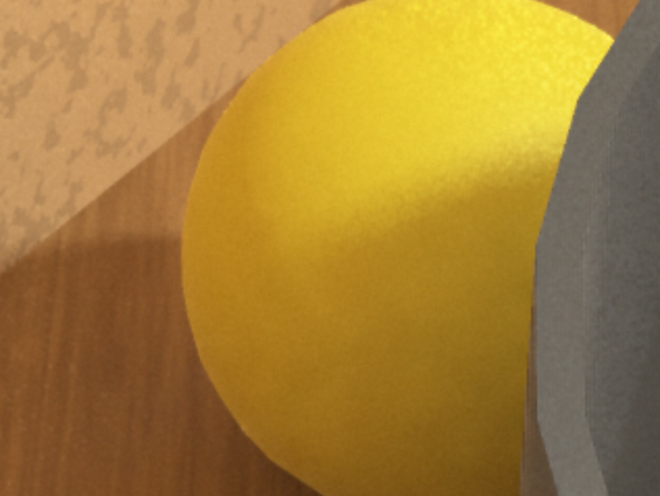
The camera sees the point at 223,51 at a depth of 44 centimetres.
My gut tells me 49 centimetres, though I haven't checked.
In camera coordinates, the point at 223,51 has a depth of 44 centimetres.
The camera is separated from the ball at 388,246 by 35 centimetres.
